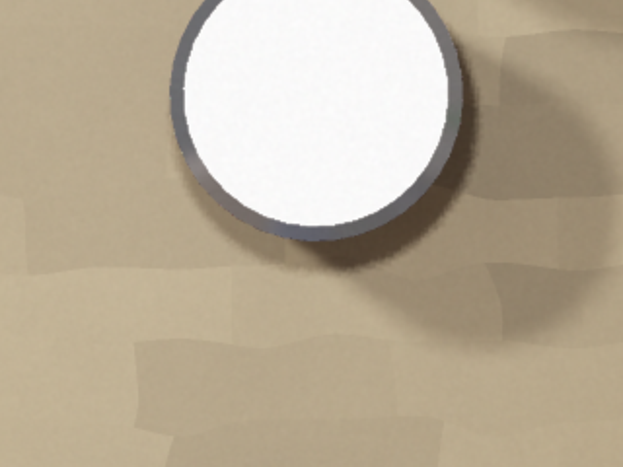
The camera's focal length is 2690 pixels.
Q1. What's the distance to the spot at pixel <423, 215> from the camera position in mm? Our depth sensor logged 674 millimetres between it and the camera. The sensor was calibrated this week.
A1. 674 millimetres from the camera.

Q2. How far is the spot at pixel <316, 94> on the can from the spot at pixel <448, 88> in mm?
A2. I get 29 millimetres.

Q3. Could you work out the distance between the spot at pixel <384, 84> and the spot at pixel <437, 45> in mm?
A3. Straight line: 14 millimetres.

